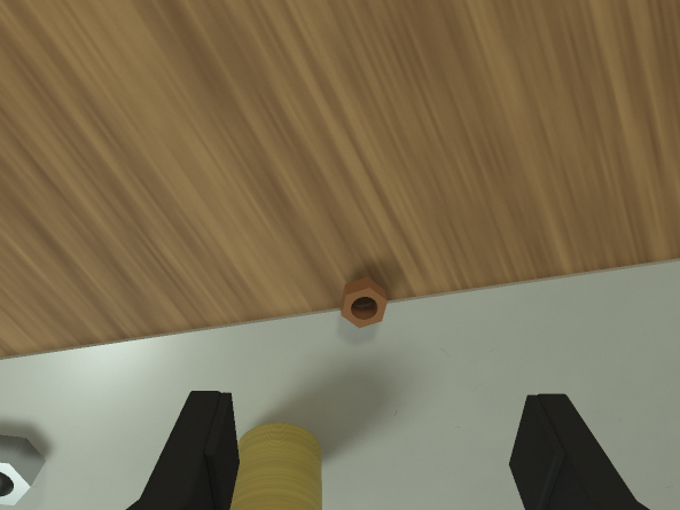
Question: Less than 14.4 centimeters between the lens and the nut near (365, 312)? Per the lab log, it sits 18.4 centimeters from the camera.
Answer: No

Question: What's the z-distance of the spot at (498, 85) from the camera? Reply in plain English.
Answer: 15.5 centimeters from the camera.

